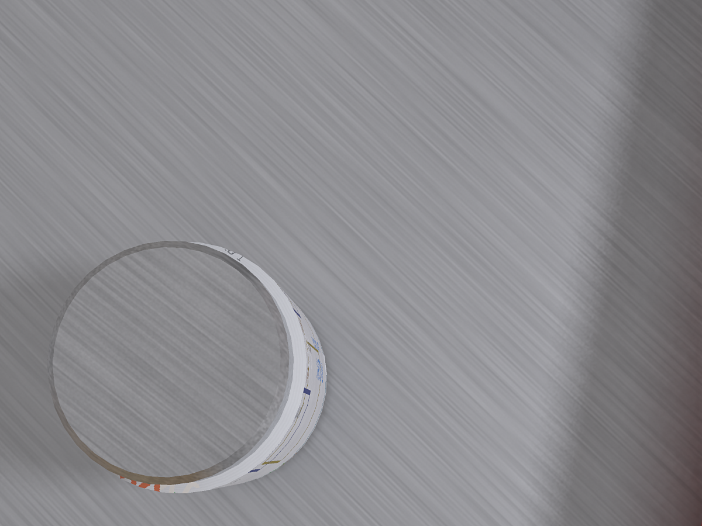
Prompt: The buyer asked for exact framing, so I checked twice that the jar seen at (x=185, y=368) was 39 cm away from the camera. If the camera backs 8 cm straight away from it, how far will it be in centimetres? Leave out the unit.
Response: 47

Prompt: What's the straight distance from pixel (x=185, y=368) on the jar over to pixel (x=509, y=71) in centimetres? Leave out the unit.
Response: 20.6

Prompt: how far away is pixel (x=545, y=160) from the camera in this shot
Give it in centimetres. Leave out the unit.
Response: 51.2

